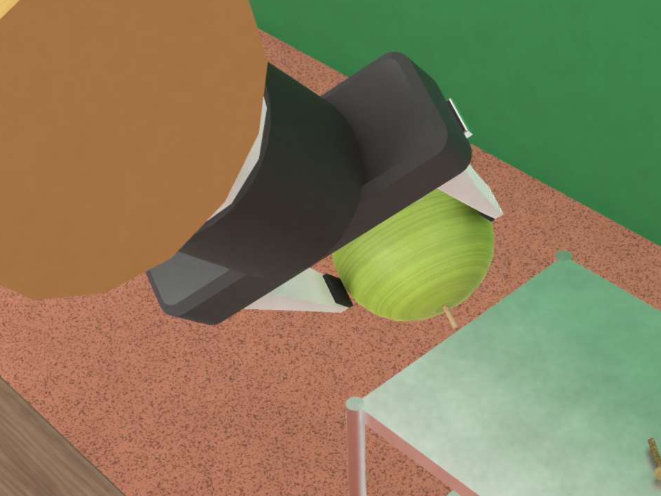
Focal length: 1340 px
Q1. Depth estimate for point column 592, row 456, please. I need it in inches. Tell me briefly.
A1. The camera is 47 inches from point column 592, row 456.

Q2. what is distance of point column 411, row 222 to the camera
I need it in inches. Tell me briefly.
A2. About 20.8 inches.

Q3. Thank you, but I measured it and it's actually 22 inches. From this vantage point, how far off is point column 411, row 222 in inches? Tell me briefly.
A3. That's 22 inches.

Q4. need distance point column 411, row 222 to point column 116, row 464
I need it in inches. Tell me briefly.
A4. Straight line: 72.4 inches.

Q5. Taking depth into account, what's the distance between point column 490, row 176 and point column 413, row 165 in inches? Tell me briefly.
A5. It comes to 98.5 inches.

